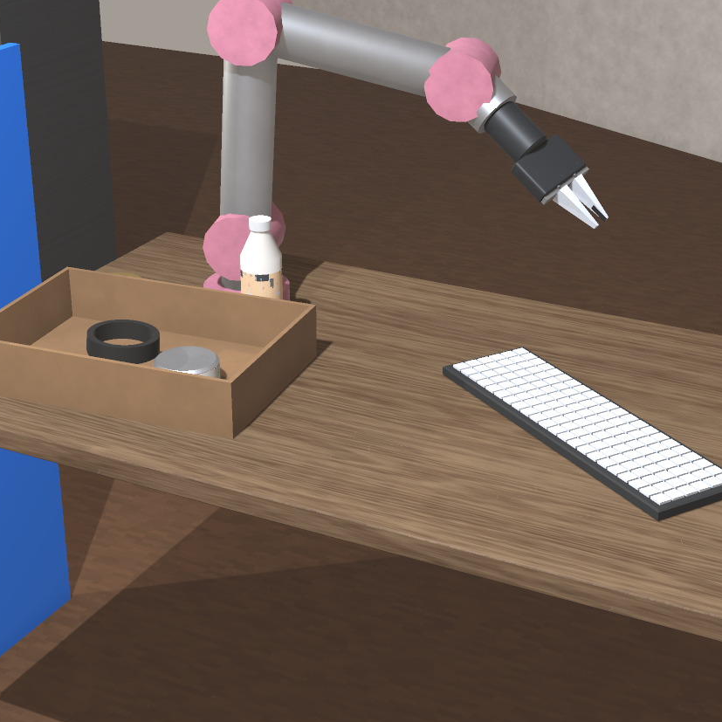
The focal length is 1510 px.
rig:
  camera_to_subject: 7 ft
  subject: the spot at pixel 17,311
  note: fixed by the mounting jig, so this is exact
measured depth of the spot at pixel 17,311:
7 ft
